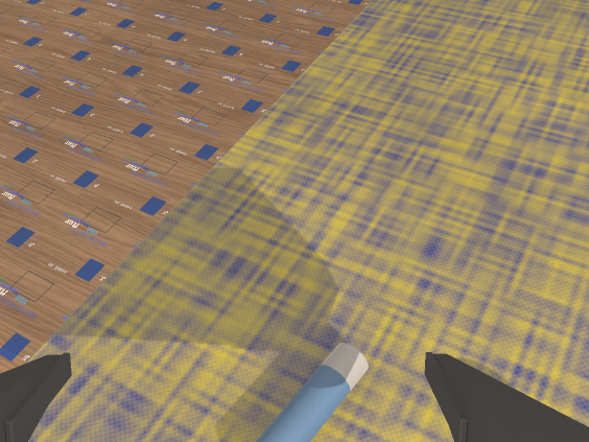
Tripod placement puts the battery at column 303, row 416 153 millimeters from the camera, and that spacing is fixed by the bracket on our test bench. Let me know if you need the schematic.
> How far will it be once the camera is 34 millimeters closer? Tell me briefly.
Going by the figure you gave, it's 119 millimeters.
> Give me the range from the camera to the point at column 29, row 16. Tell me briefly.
It's 1743 millimeters away.
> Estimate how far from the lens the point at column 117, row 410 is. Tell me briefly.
169 millimeters.
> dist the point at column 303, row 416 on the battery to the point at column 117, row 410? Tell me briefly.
54 millimeters
